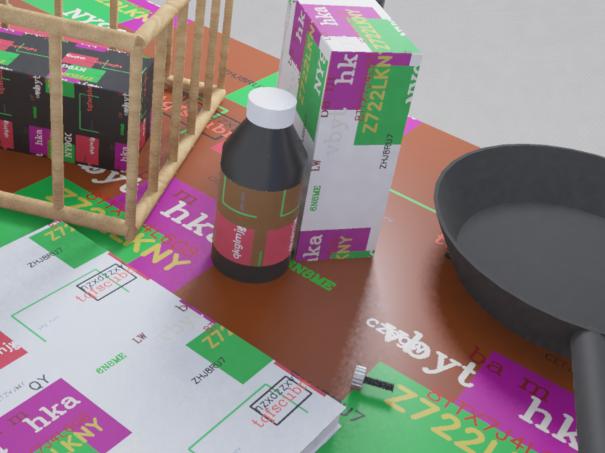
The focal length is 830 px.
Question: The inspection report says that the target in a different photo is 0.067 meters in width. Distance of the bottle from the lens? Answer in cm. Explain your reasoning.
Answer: Actual span ≈ 5.4 cm
Edge pixels: (219, 178), (302, 192)
Span in the image = √((302 - 219)² + (192 - 178)²) = 84 px
Depth = focal length · actual span / span in the image = 830 · 5.4 / 84 = 53.4 cm
